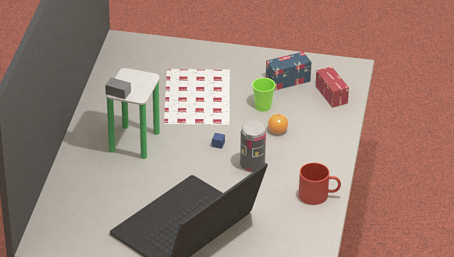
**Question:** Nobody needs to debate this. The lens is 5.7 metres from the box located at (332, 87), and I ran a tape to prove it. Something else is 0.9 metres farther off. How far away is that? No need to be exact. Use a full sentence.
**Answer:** That comes to 6.6 metres.

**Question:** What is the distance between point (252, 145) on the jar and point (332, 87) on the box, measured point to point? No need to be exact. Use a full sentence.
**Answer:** A string stretched from point (252, 145) on the jar to point (332, 87) on the box would measure 0.5 metres.

